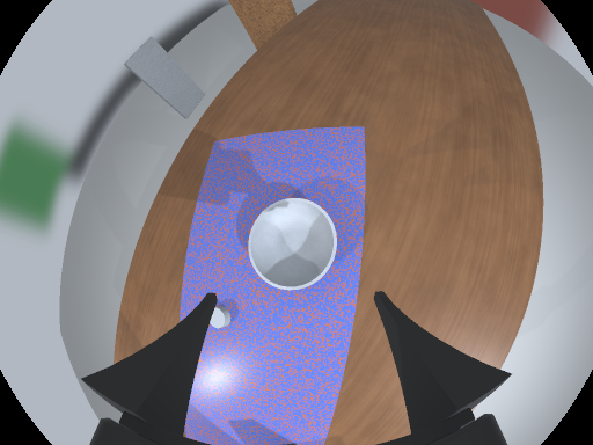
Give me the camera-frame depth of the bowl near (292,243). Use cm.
21.2 cm or so.

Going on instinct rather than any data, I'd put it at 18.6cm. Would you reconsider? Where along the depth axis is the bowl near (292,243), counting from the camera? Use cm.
Estimated at 21.2 cm.

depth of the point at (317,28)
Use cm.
The camera is 32 cm from the point at (317,28).

